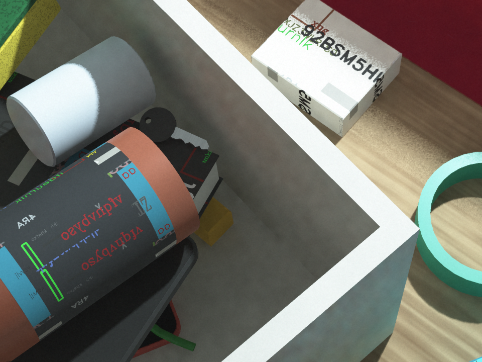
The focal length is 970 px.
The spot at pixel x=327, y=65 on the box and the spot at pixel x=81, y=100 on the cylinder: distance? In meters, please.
0.191

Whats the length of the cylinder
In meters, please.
0.083

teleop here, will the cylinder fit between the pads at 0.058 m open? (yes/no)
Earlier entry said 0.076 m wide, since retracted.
Yes.

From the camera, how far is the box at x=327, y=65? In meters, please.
0.661

